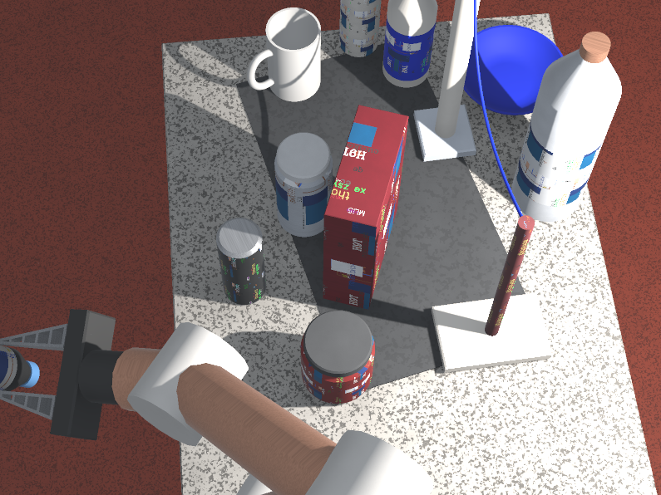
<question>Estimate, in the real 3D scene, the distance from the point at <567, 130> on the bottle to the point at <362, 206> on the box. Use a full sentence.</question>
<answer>Between the point at <567, 130> on the bottle and the point at <362, 206> on the box, the distance is 0.25 m.</answer>
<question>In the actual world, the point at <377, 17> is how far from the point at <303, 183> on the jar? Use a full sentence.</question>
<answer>Measured in 3D, the distance from the point at <303, 183> on the jar to the point at <377, 17> is 0.31 m.</answer>
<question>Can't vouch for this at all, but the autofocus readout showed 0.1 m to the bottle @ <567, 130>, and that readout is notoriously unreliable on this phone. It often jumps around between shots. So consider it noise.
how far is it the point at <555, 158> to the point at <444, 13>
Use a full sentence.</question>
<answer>The 3D distance between the point at <555, 158> and the point at <444, 13> comes to 1.21 m.</answer>
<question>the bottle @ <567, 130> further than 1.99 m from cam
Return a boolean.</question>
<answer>False</answer>
